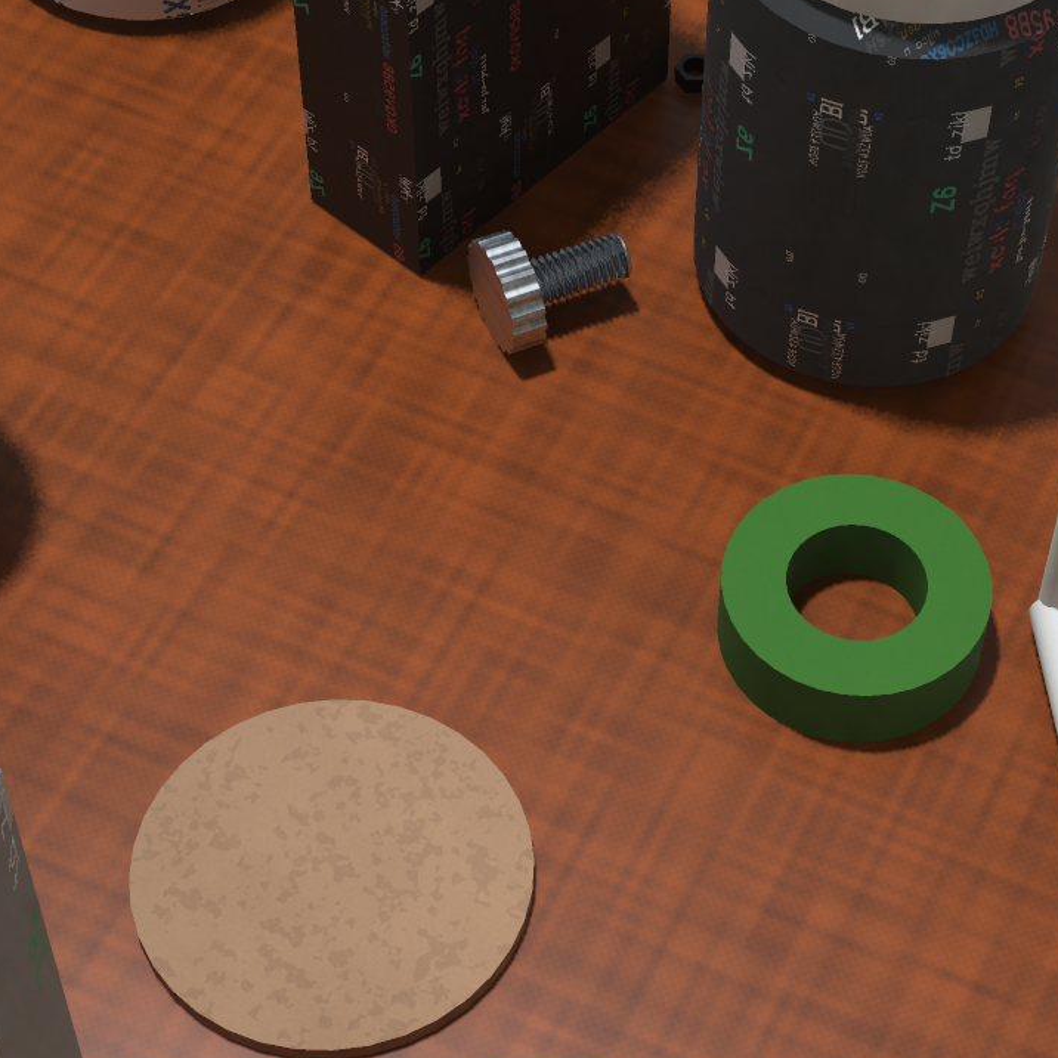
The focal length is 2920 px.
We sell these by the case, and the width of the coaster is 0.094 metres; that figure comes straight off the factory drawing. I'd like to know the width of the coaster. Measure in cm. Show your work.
Physical size ≈ 9.4 cm (as stated)
So the width is 9.4 cm.
